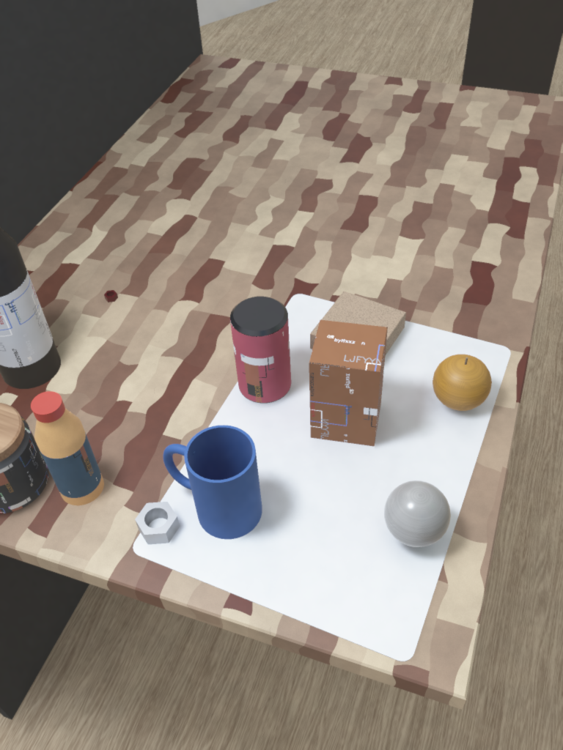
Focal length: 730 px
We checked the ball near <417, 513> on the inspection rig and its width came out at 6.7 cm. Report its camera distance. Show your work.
Physical size = 6.7 cm (given)
Opposite edges: (384, 513), (450, 513)
Size in the image = 450 - 384 = 66 px
Distance = focal length * physical size / size in the image = 730 * 6.7 / 66 = 74.1 cm
